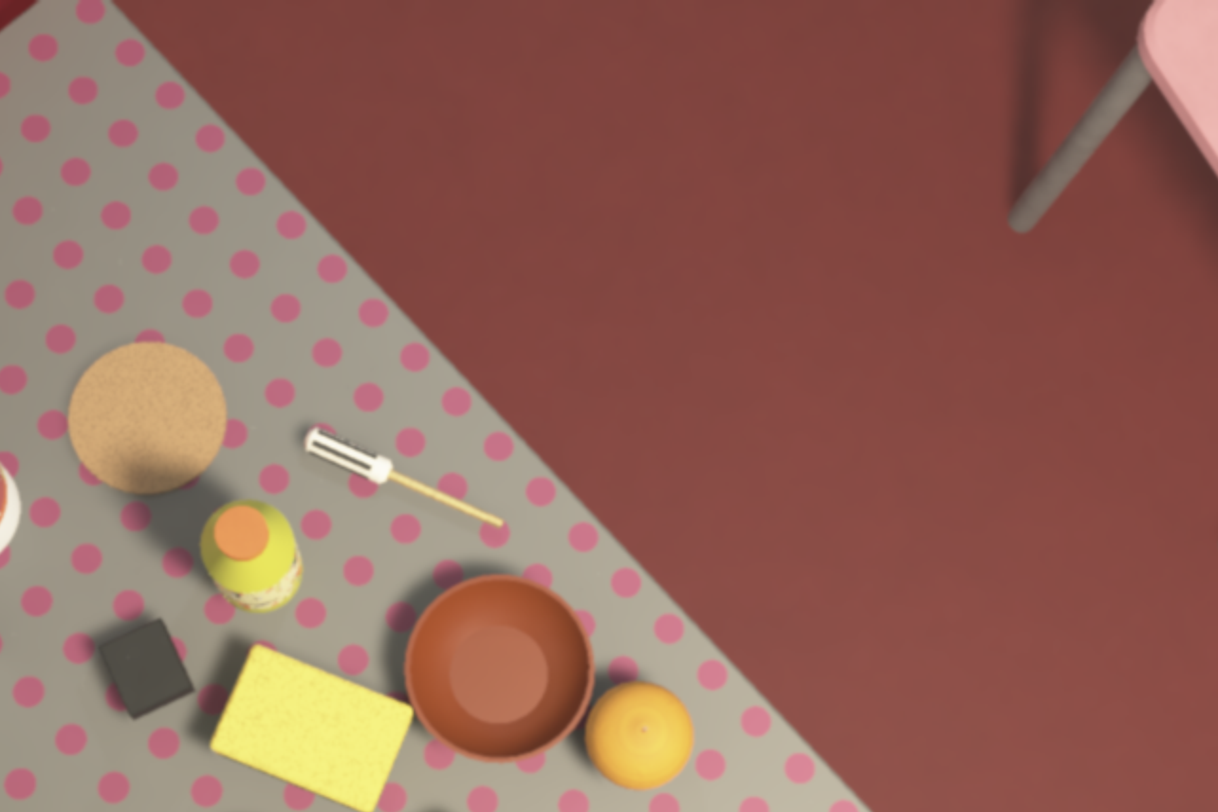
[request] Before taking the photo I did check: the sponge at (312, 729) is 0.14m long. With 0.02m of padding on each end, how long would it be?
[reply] 0.18m
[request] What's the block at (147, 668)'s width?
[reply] 0.05m
